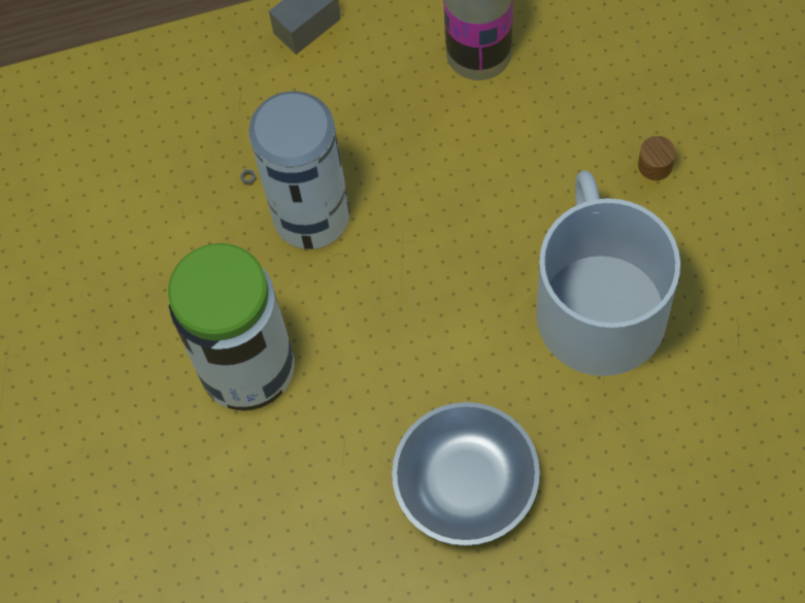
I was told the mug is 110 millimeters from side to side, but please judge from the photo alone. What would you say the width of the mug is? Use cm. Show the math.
Depth ≈ 108.0 cm
Edges: (542, 250), (668, 315)
Span in pixels = √((668 − 542)² + (315 − 250)²) = 142 px
Focal length ≈ 1700 px
Real span = depth × span in pixels / focal length = 108.0 × 142 / 1700 = 9.0 cm
